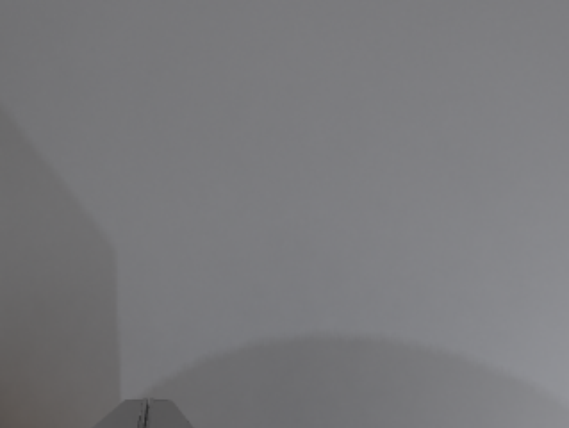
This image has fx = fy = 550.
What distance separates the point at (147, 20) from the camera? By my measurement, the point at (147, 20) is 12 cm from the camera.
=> 12 cm
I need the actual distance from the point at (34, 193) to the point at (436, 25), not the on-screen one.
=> 9.3 cm
